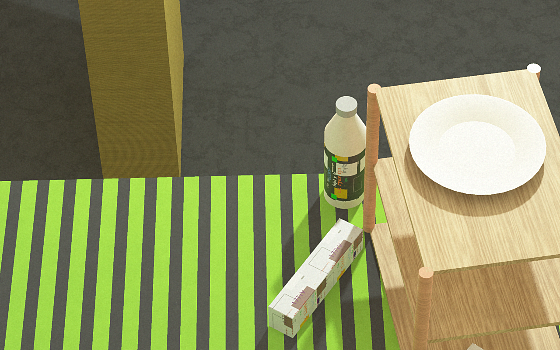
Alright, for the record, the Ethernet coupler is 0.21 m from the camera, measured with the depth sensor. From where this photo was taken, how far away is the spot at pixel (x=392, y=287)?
2.34 m

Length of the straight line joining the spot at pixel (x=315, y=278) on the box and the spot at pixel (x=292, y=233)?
0.13 m

